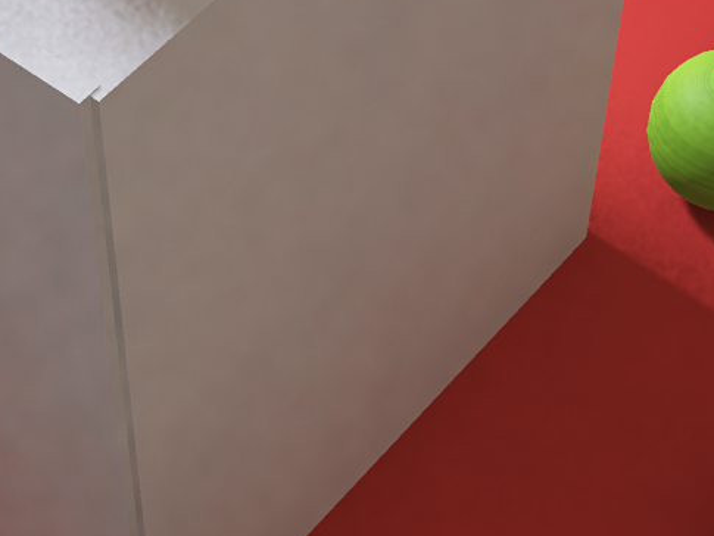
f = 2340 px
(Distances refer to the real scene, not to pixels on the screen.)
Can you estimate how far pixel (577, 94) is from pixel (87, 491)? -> ~280 millimetres
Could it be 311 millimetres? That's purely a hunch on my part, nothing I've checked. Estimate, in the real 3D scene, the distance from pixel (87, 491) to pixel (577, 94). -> ~280 millimetres
